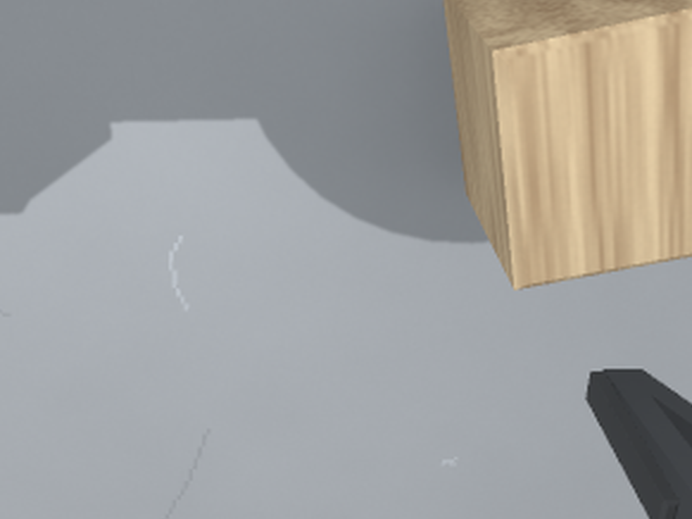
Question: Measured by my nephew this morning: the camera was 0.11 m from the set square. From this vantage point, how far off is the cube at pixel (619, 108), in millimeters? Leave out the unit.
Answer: 109

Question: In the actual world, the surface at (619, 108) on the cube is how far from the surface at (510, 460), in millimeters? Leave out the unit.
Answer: 84

